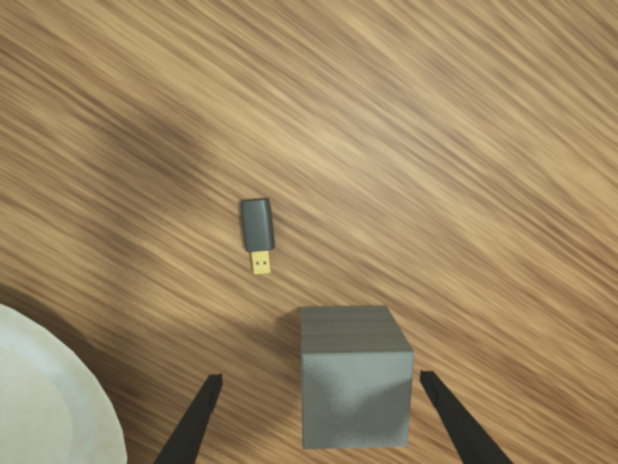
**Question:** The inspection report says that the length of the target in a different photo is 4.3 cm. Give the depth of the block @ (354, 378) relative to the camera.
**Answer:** about 14.2 cm

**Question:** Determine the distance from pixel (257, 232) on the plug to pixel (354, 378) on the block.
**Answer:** about 7.8 cm

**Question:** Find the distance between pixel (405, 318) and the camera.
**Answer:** about 18.7 cm

